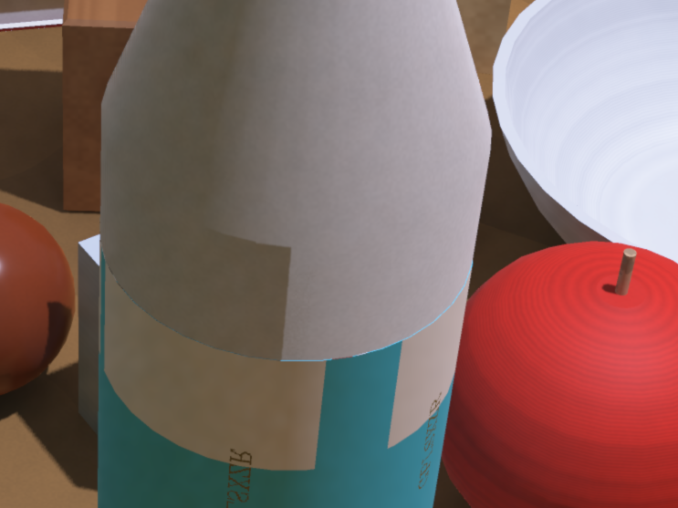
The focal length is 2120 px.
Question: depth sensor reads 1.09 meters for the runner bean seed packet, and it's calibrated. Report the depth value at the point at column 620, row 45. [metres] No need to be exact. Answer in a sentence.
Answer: I'd say 0.55 meters.

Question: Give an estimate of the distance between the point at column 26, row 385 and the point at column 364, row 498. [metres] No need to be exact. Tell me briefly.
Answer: Estimated: 0.15 meters.

